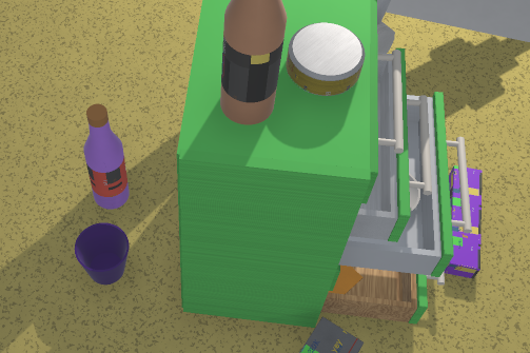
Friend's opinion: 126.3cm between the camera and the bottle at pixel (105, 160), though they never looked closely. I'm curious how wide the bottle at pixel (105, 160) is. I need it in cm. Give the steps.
Depth ~ 114.9 cm
Opposite edges: (85, 160), (123, 152)
Apparent size = sqrt((123 - 85)**2 + (160 - 152)**2) = 39 px
Focal length ~ 760 px
True size = depth * apparent size / focal length = 114.9 * 39 / 760 = 5.9 cm
